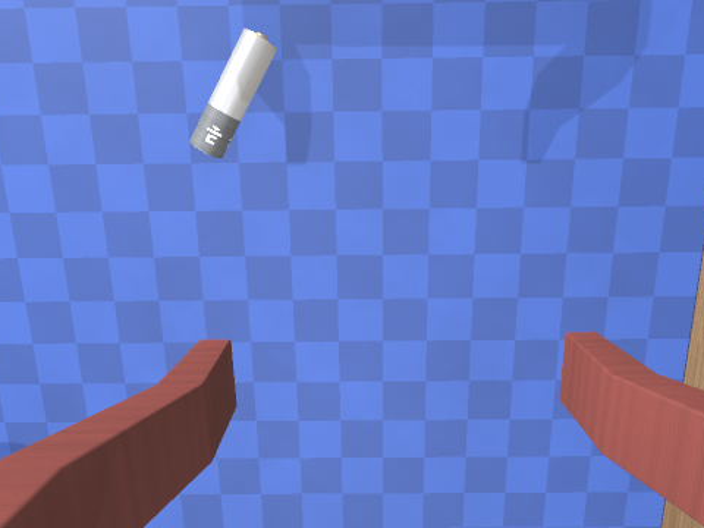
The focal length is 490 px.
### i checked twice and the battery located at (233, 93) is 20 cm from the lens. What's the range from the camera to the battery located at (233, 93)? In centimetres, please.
20 centimetres

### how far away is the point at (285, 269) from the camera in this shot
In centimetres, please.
23.2 centimetres

